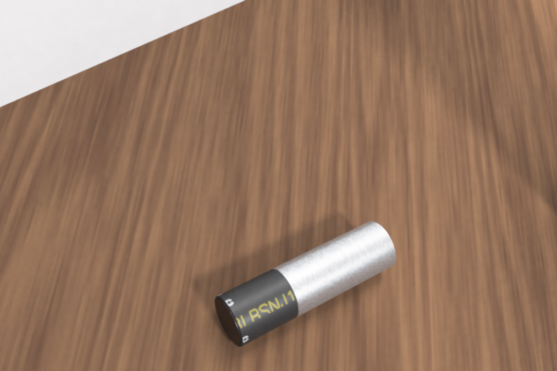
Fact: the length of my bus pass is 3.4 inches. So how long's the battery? roughly 2 inches
